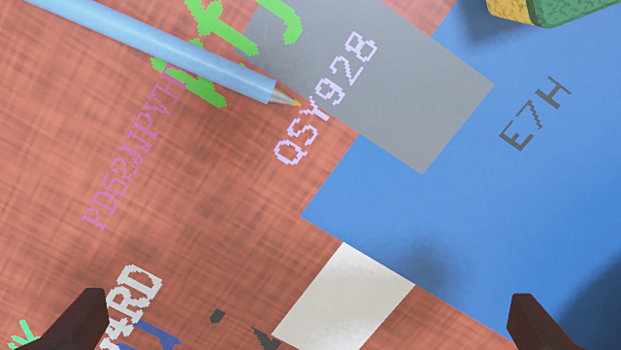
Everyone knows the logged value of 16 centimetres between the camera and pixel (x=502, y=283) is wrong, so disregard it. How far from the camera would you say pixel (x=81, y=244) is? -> 16.3 centimetres
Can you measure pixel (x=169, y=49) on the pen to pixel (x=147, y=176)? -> 4.2 centimetres
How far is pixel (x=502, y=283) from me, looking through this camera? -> 17 centimetres
